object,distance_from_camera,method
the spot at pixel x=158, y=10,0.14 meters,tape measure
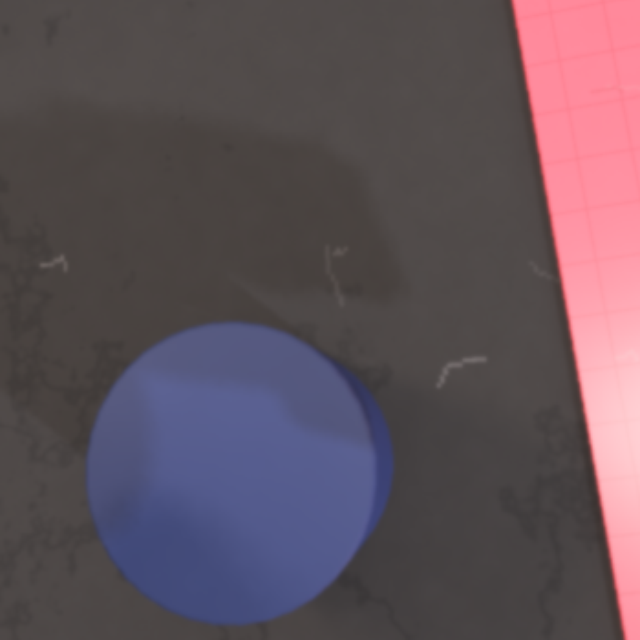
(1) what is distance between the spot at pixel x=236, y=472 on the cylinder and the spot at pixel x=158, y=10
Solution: 0.082 meters
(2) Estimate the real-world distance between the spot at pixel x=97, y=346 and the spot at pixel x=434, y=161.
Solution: 0.059 meters
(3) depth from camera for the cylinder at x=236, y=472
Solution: 0.098 meters
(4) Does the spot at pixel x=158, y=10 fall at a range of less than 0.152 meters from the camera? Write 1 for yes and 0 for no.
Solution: 1
